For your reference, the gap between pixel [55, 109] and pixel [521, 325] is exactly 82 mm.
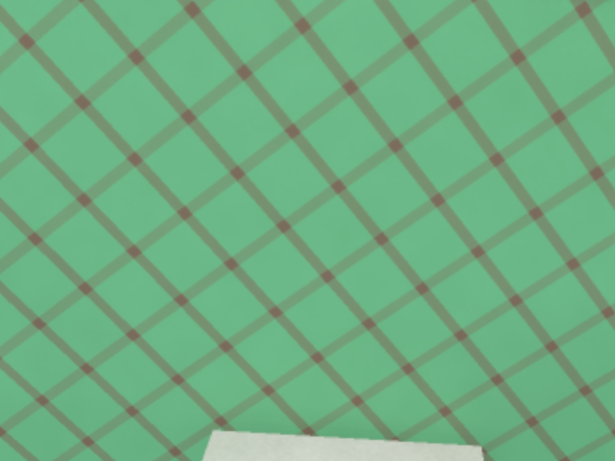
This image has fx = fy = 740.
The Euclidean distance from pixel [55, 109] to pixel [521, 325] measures 82 mm.
